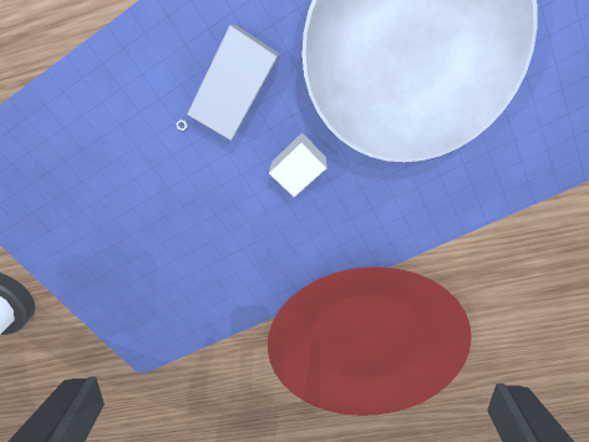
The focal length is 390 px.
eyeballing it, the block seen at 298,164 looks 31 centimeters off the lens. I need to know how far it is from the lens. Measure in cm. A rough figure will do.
37 centimeters
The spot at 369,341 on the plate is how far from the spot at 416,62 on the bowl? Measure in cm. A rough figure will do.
34 centimeters
